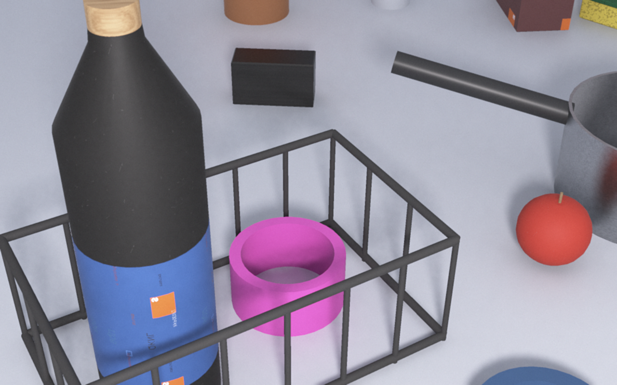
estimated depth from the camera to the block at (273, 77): 97.3cm
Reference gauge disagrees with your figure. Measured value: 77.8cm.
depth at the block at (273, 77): 77.8cm
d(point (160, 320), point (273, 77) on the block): 36.9cm
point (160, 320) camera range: 45.2cm
